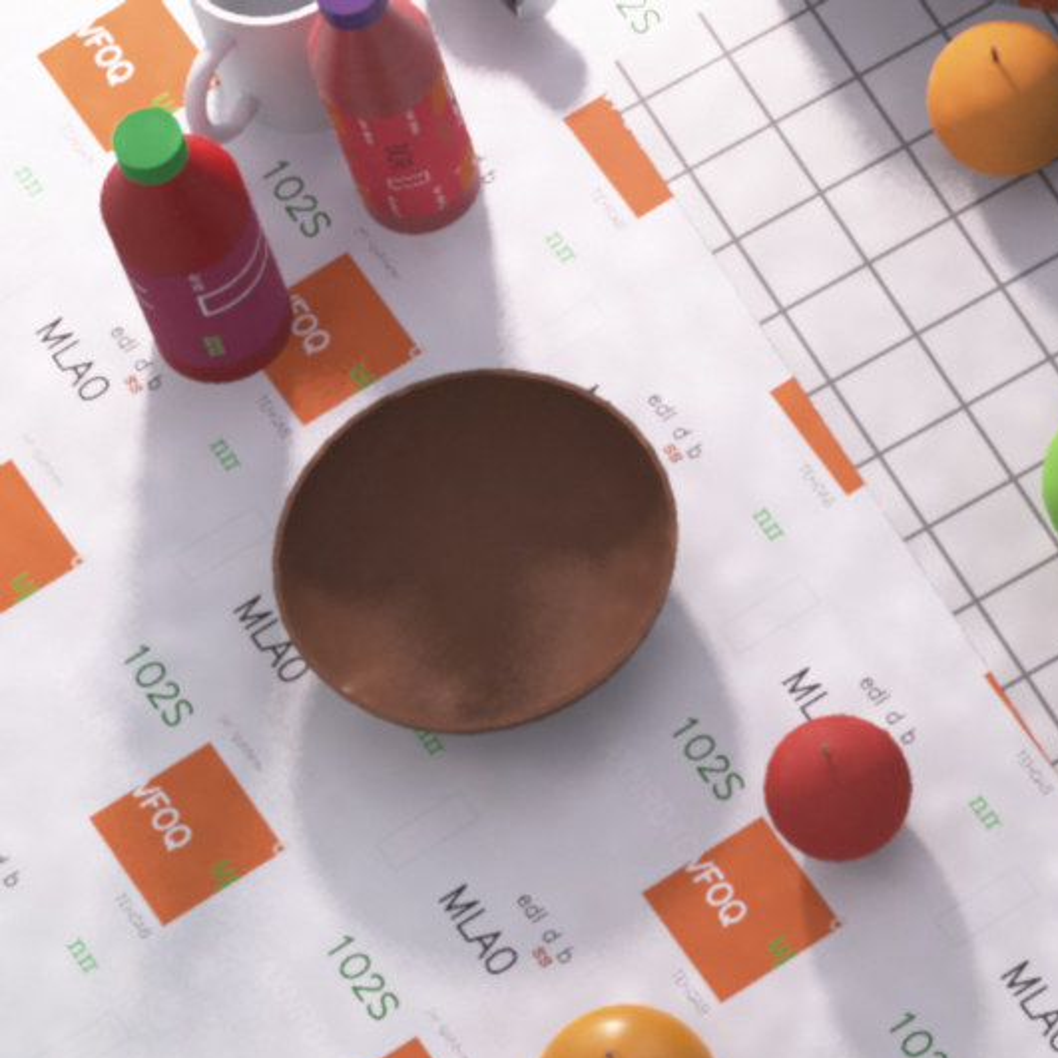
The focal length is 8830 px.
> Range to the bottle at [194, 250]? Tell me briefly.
The camera sees the bottle at [194, 250] at a depth of 3.7 metres.
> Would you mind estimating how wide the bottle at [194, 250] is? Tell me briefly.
The true width of the bottle at [194, 250] is 0.06 metres.
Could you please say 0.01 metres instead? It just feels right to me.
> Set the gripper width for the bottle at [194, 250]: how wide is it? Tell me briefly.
Edge to edge, the bottle at [194, 250] spans 0.06 metres.
